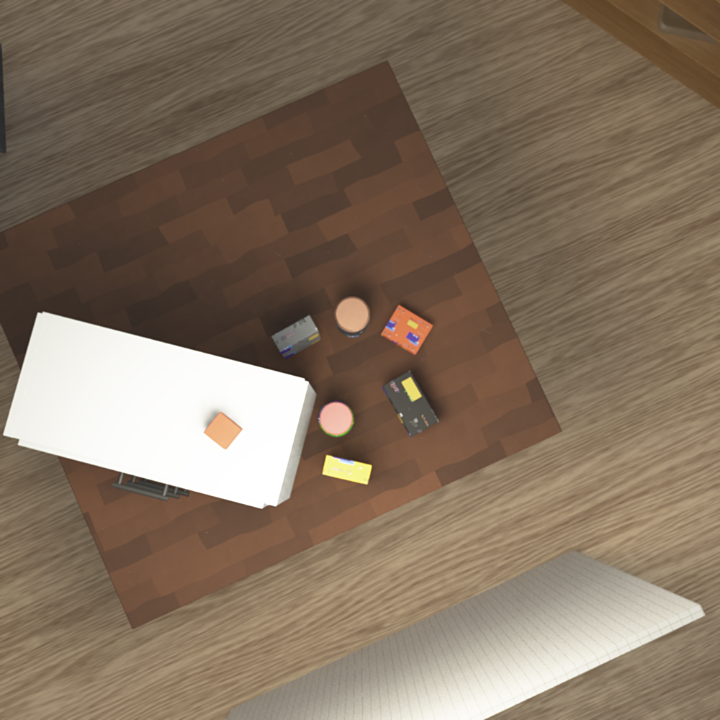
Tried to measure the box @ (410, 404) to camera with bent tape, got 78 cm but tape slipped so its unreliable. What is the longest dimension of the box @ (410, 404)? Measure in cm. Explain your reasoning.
Depth ≈ 236.0 cm
Endpoints: (395, 379), (424, 429)
Size in pixels = sqrt((424 - 395)^2 + (429 - 379)^2) = 58 px
Focal length ≈ 1130 px
True size = depth * size in pixels / focal length = 236.0 * 58 / 1130 = 12.1 cm
